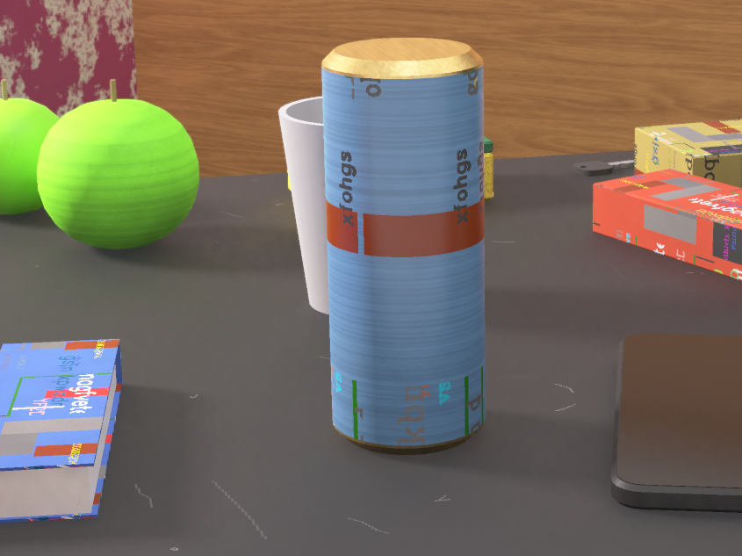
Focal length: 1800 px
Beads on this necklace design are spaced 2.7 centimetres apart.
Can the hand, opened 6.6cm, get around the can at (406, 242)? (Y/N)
Y
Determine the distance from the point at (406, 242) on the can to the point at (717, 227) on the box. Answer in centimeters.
25.3cm
